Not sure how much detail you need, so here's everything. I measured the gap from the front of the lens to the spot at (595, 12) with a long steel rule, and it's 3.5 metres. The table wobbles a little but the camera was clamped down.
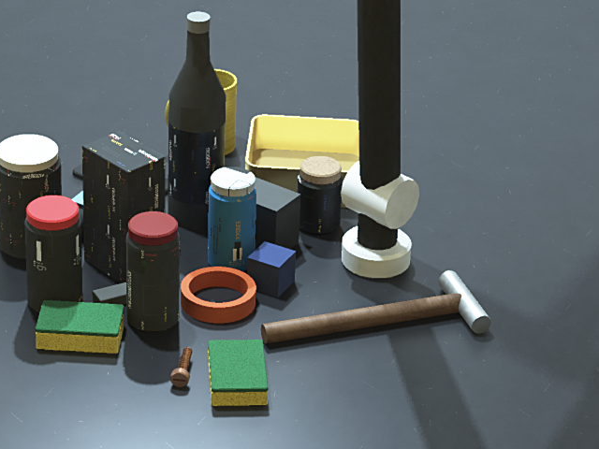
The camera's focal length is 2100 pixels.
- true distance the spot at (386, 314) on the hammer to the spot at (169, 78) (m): 0.74
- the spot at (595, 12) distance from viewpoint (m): 3.5
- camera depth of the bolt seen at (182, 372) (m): 2.53
